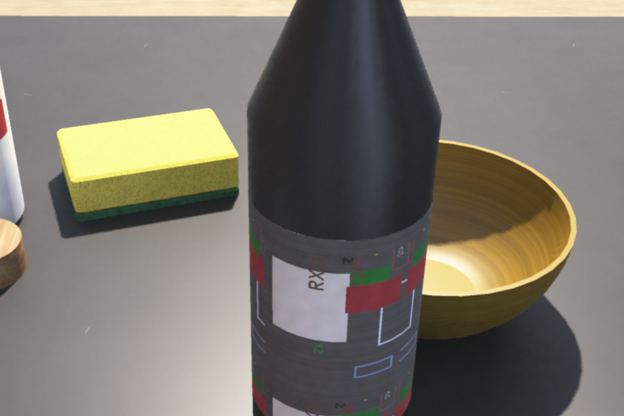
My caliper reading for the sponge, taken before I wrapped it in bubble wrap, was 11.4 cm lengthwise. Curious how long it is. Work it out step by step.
Real size ≈ 11.4 cm (given)
No estimate is needed, so the answer is 11.4 cm.
